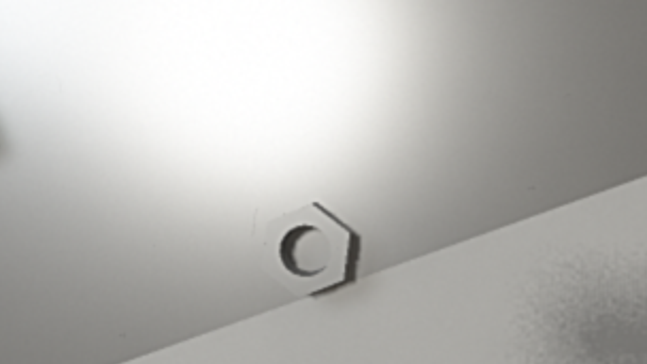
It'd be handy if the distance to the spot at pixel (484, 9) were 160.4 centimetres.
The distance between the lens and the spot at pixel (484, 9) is 33.2 centimetres.
